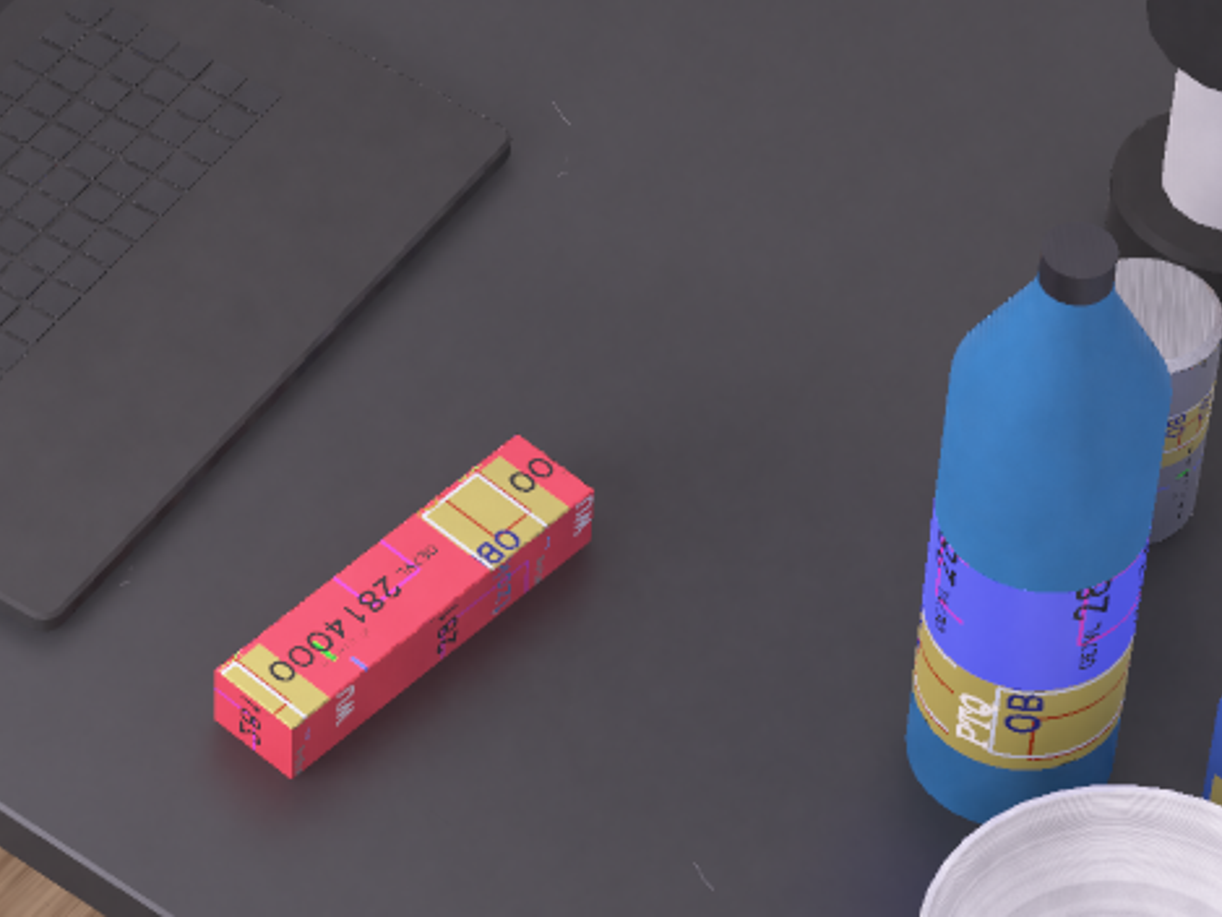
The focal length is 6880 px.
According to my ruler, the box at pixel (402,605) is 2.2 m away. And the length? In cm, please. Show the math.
Distance ≈ 220.0 cm (from the question)
Edge pixels: (237, 737), (569, 472)
Apparent size = √((569 − 237)² + (737 − 472)²) = 425 px
Physical size = distance × apparent size / focal length = 220.0 × 425 / 6880 = 13.6 cm
